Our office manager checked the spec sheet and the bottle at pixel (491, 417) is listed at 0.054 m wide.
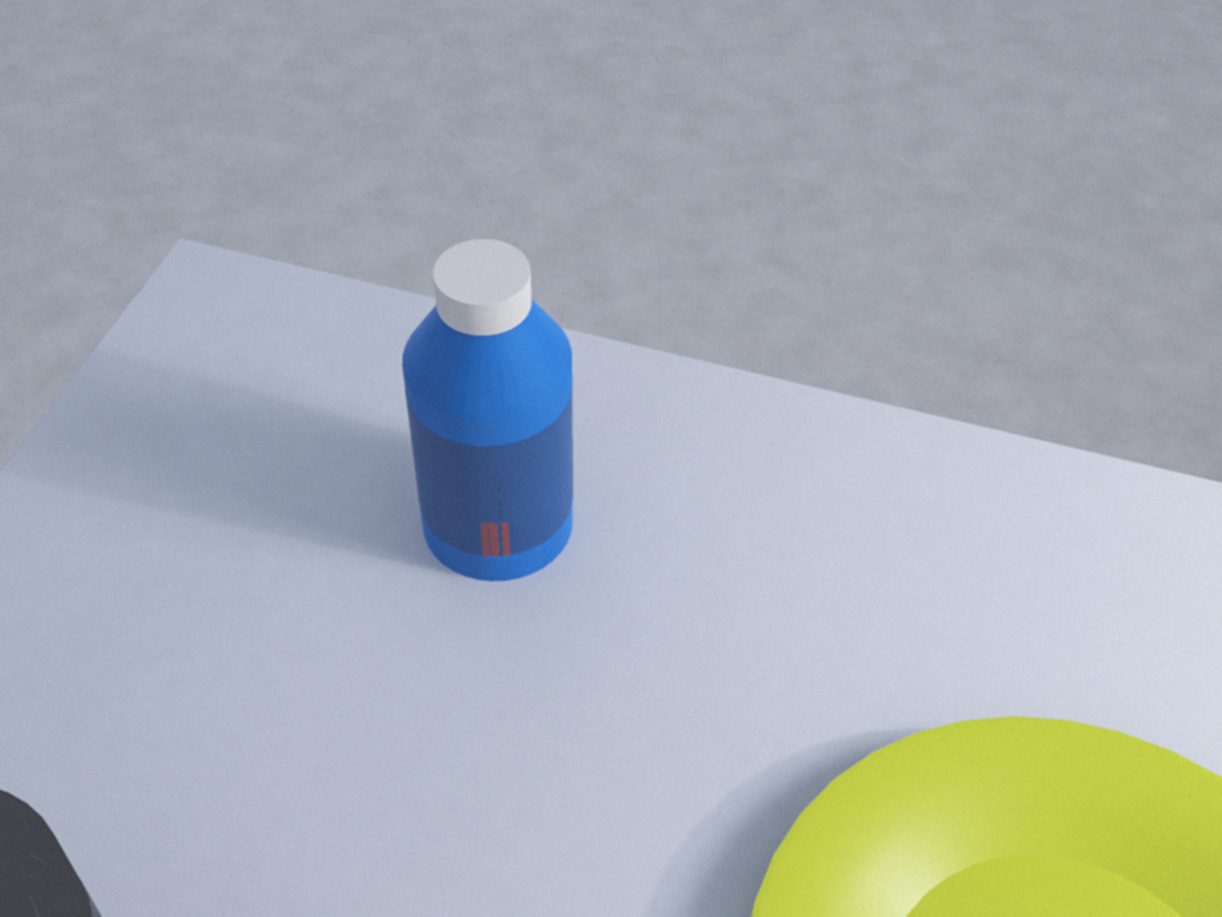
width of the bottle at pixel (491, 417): 0.054 m
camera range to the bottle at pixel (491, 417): 0.471 m
